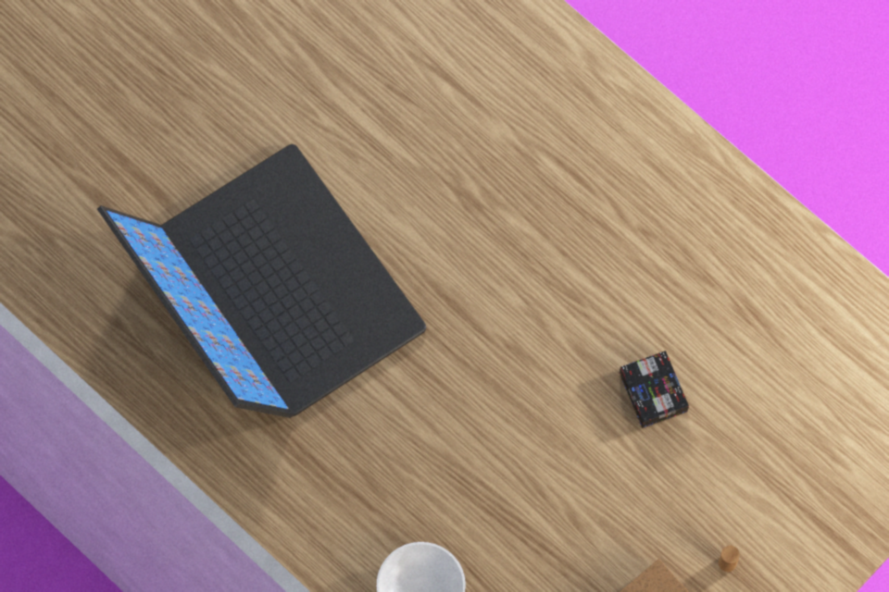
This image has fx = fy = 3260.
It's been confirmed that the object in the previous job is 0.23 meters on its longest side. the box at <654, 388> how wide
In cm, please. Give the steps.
Depth ≈ 460.3 cm
Edge pixels: (629, 399), (677, 379)
Size in the image = √((677 - 629)² + (399 - 379)²) = 52 px
Real size = depth · size in the image / focal length = 460.3 · 52 / 3260 = 7.3 cm
